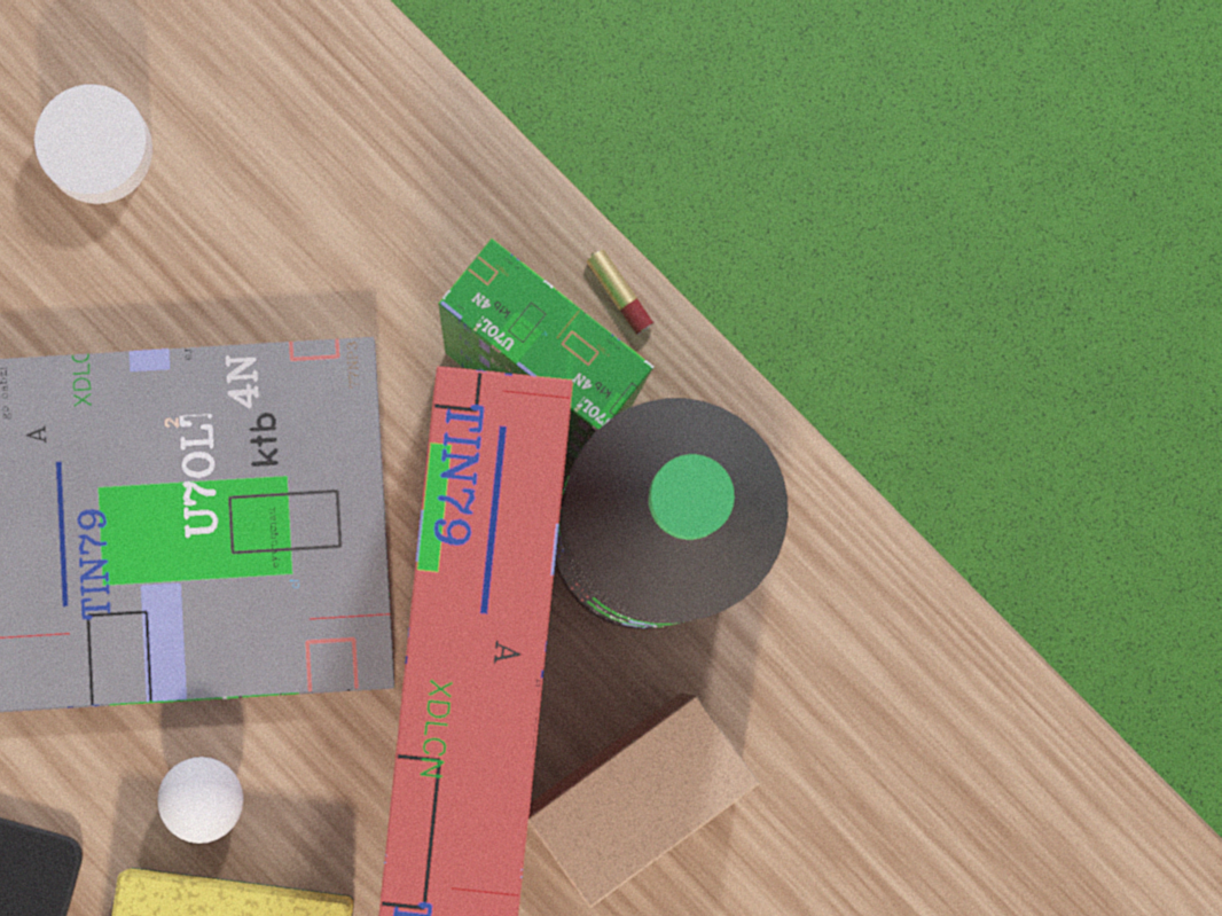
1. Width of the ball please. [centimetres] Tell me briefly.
About 3.9 cm across.
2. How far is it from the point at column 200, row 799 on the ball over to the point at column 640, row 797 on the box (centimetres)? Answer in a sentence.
That's roughly 20.8 cm.
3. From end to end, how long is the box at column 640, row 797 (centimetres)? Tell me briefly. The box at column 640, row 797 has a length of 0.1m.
From what you told me, 10 cm.
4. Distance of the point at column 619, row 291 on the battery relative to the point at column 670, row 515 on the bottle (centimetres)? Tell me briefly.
Straight line: 35 cm.
